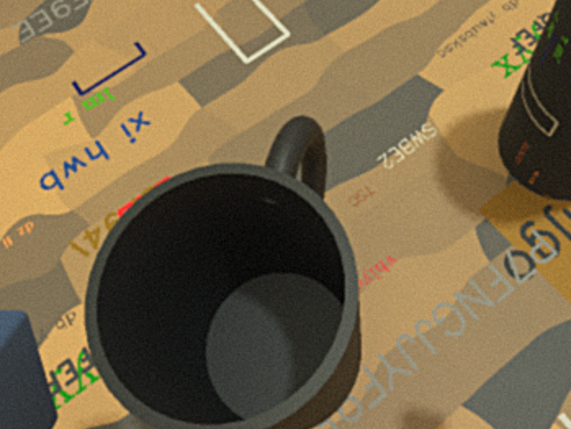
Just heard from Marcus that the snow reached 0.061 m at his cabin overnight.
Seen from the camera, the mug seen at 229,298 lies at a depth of 0.233 m.
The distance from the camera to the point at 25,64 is 0.3 m.
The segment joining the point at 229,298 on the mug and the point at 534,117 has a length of 0.139 m.
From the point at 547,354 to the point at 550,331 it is 0.009 m.
